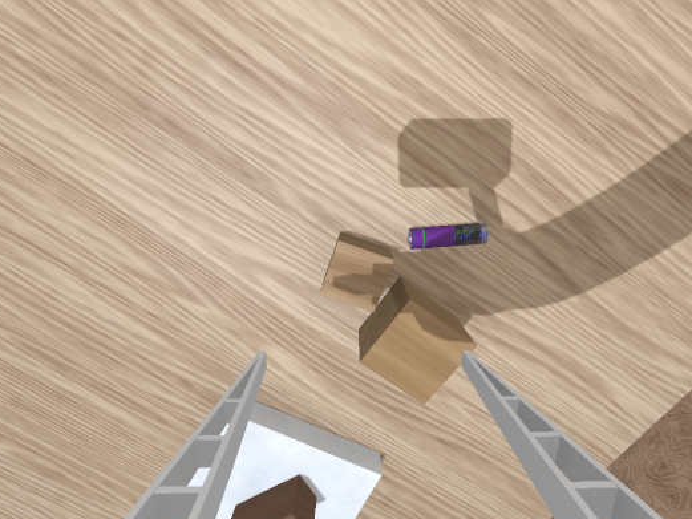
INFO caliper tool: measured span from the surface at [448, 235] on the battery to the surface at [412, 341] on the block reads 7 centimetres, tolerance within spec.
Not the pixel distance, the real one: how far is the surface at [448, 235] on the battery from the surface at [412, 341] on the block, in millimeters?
70 mm
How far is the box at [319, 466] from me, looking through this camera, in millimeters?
258 mm
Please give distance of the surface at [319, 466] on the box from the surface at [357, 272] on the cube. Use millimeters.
150 mm
